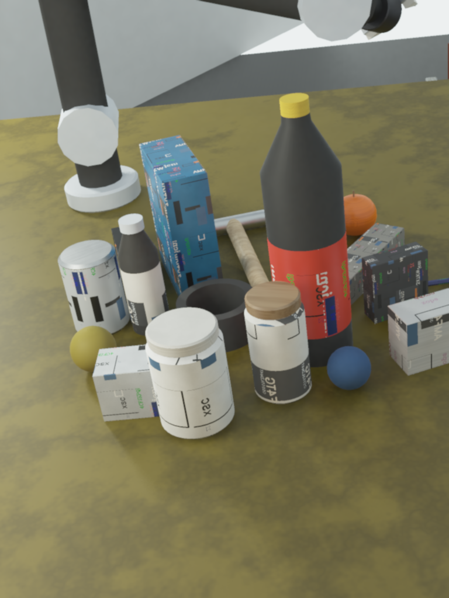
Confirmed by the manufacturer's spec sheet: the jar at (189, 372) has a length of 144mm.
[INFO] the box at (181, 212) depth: 1115mm
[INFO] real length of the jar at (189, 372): 144mm
